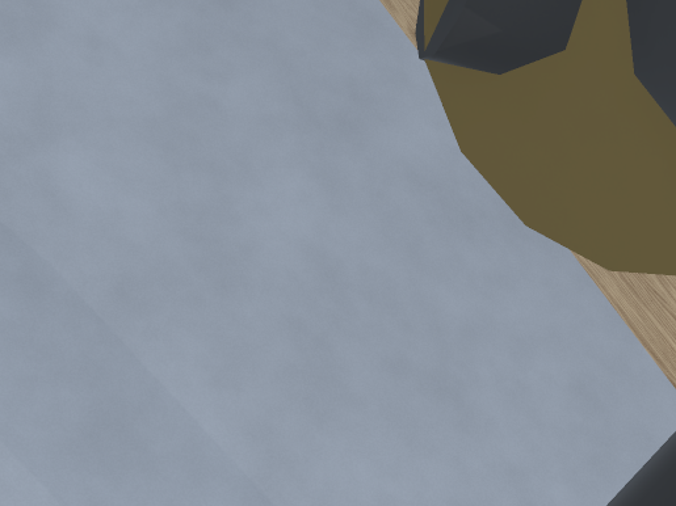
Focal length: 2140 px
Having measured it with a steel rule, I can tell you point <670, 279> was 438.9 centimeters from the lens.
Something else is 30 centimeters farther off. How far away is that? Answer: 468.9 centimeters
